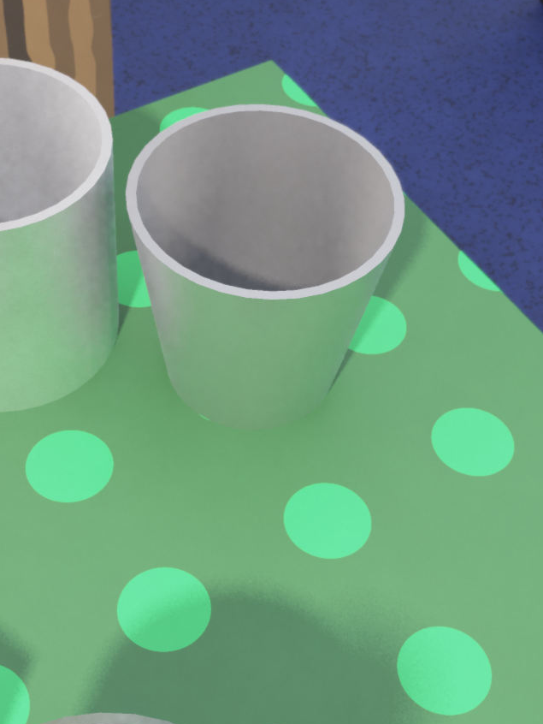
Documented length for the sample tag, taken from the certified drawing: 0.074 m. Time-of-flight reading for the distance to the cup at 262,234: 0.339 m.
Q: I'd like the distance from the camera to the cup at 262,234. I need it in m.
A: 0.339 m
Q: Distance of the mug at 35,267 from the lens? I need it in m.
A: 0.29 m
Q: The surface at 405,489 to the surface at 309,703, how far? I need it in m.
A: 0.064 m
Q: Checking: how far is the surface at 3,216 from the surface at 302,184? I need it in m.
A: 0.088 m
